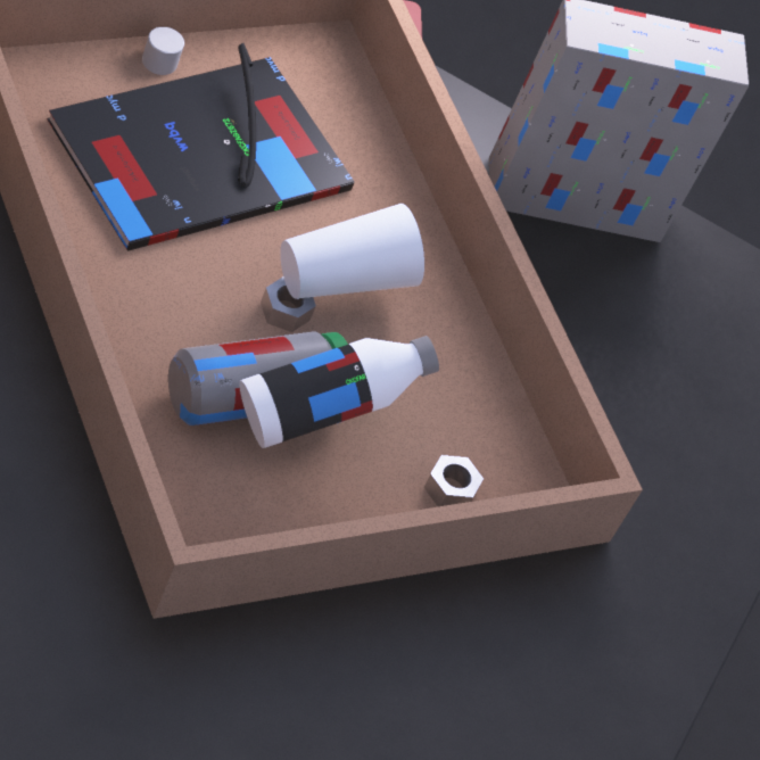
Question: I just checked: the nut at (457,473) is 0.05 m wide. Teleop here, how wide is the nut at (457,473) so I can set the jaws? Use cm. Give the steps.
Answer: Actual span = 5.0 cm (your figure)
So the width is 5.0 cm.
